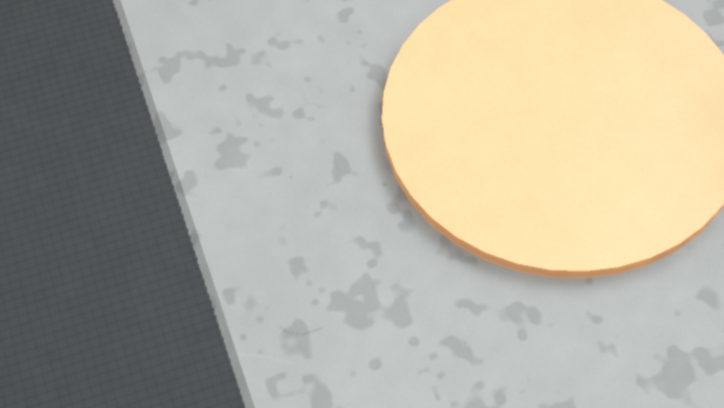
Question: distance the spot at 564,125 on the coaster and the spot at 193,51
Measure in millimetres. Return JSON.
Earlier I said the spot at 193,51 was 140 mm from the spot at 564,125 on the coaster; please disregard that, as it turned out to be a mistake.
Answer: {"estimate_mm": 107}

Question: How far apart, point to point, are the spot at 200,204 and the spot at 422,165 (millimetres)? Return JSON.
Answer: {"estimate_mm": 59}

